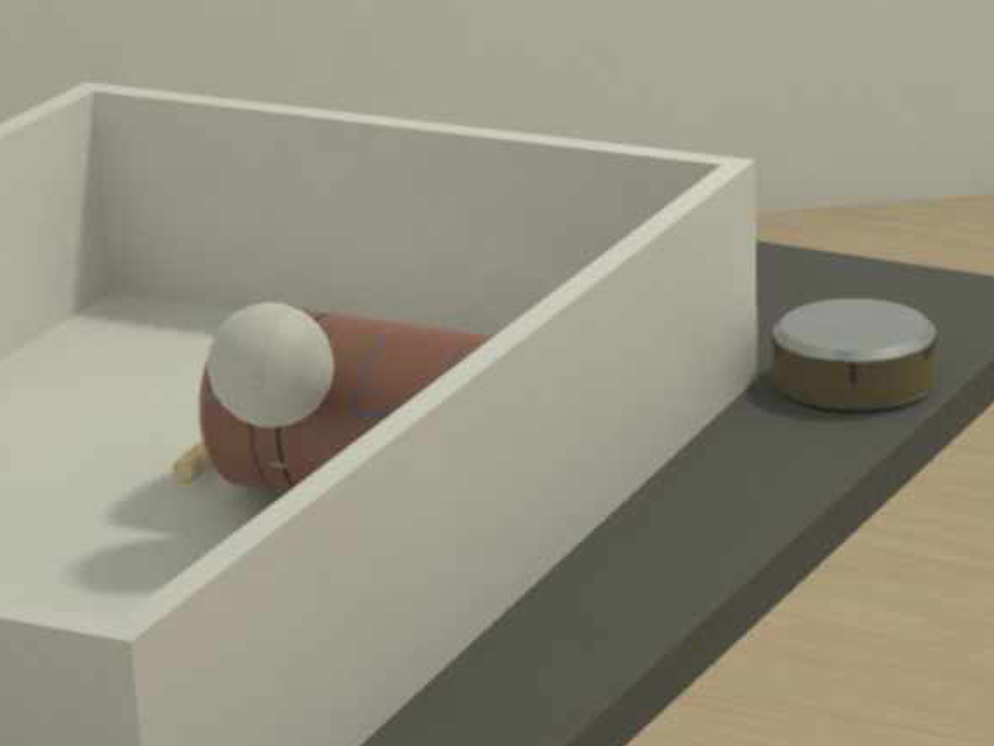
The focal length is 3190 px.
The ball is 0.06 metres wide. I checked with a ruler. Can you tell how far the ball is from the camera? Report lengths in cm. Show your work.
Actual size ≈ 6.0 cm (given)
Edges: (226, 320), (314, 408)
Size in the image = √((314 - 226)² + (408 - 320)²) = 124 px
Distance = focal length · actual size / size in the image = 3190 · 6.0 / 124 = 154.4 cm
